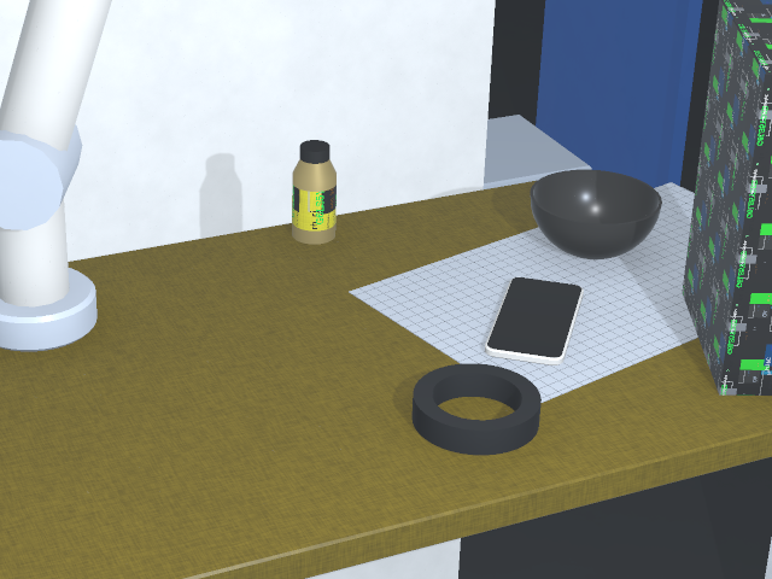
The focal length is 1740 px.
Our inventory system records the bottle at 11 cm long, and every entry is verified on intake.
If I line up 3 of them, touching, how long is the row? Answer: 33 cm
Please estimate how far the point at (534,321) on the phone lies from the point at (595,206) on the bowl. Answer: 25 cm
